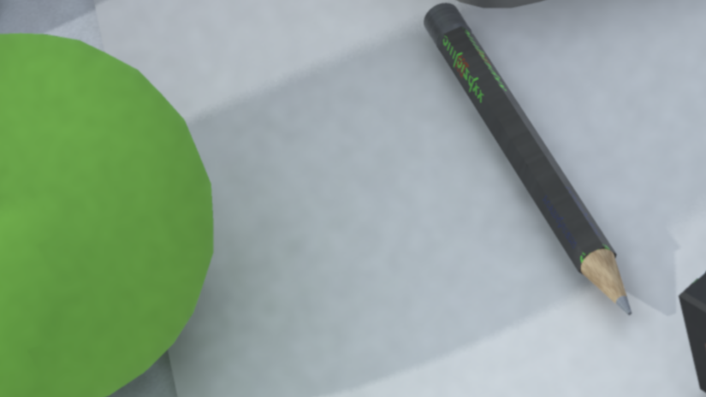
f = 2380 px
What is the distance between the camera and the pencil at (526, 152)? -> About 465 millimeters from the camera.
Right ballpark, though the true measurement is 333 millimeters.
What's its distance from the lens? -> I'll go with the given 333 millimeters.
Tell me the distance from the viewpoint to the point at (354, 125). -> That's 354 millimeters.
